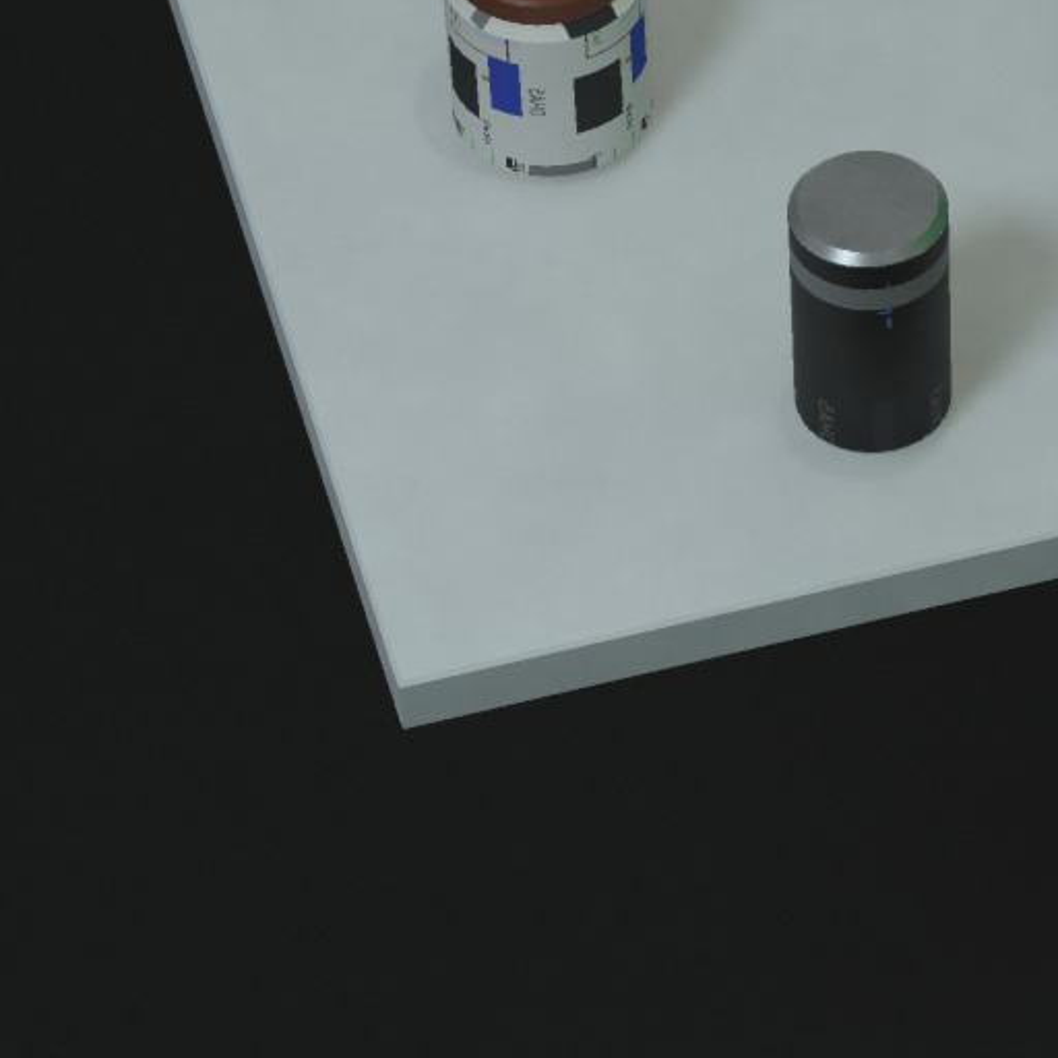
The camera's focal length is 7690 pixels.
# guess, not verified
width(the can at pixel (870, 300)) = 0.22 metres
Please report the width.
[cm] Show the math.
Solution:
Depth ≈ 316.1 cm
Endpoints: (792, 305), (949, 299)
Size in pixels = sqrt((949 - 792)^2 + (305 - 299)^2) = 157 px
True size = depth * size in pixels / focal length = 316.1 * 157 / 7690 = 6.5 cm
